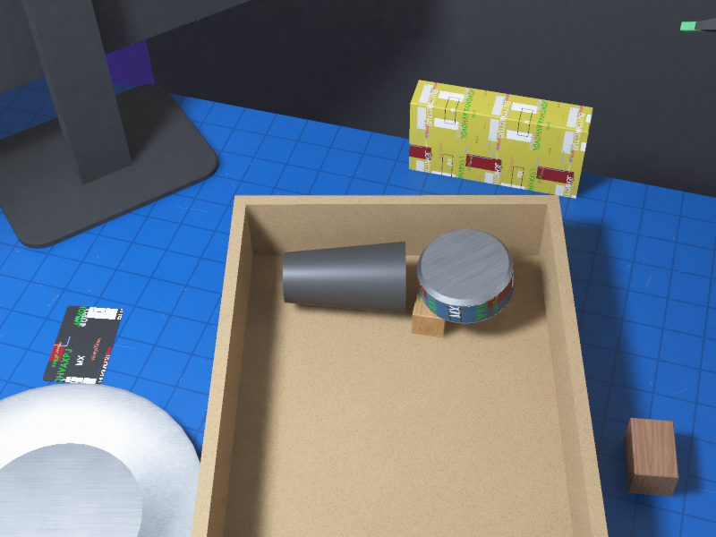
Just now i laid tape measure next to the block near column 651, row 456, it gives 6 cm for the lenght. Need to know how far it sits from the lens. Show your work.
True size = 6.0 cm, as given
Edges: (649, 419), (654, 494)
Size in pixels = √((654 - 649)² + (494 - 419)²) = 75 px
Focal length ≈ 1070 px
Depth = focal length · true size / size in pixels = 1070 · 6.0 / 75 = 85.6 cm
